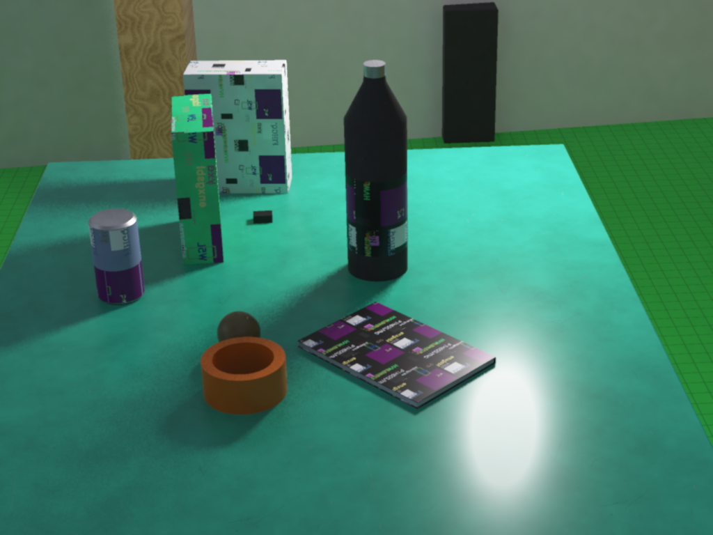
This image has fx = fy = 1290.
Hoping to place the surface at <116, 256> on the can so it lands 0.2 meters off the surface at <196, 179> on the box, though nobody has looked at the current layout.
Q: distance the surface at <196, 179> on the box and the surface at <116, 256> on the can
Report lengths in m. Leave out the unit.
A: 0.17
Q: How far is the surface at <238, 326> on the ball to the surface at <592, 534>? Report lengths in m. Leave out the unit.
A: 0.54
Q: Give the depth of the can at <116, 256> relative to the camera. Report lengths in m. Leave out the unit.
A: 1.77
